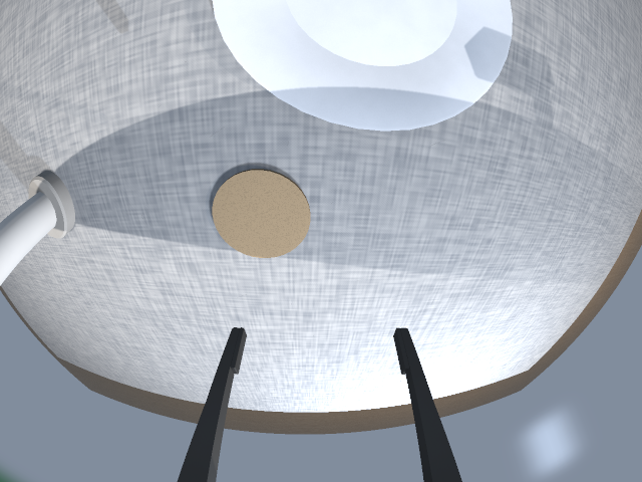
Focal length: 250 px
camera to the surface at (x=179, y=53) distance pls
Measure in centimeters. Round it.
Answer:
14cm
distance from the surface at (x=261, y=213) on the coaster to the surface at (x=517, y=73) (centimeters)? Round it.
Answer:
28cm
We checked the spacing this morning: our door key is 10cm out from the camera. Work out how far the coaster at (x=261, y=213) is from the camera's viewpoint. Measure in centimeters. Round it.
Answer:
22cm
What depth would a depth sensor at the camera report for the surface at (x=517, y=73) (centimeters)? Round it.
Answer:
15cm
